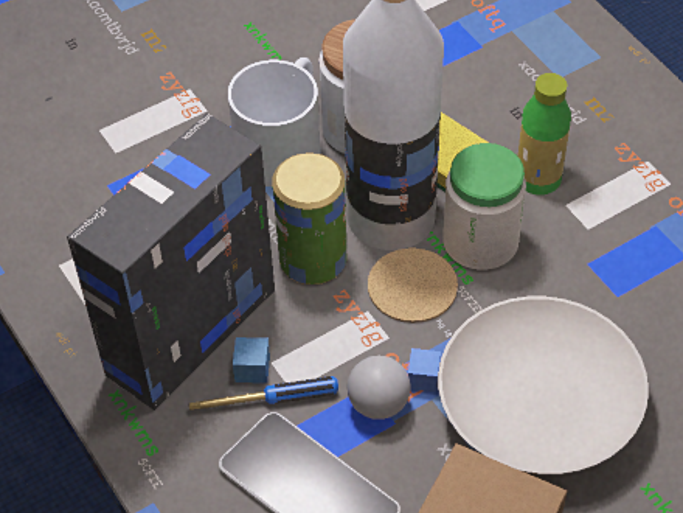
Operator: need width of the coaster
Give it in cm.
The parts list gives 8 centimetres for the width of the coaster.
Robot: 8 centimetres.
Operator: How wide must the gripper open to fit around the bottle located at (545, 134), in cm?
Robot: Roughly 4 centimetres.
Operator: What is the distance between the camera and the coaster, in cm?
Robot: Roughly 134 centimetres.
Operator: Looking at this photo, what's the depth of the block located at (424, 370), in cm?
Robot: Roughly 126 centimetres.
